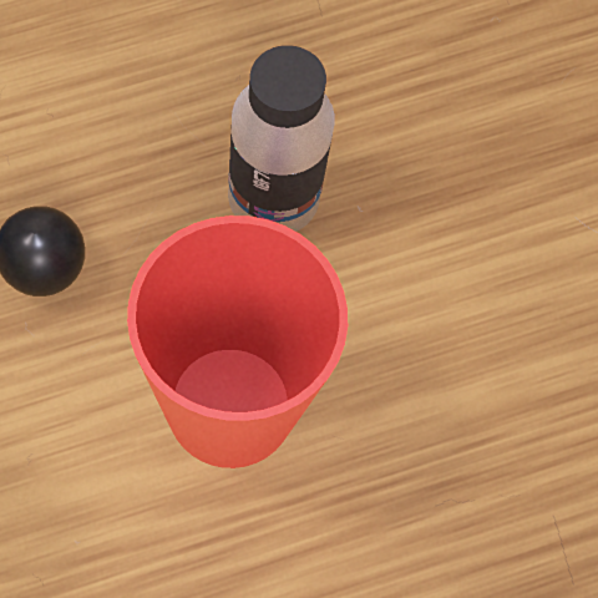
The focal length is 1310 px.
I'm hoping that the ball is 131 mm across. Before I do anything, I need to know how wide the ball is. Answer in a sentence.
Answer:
I'd say 38 mm.
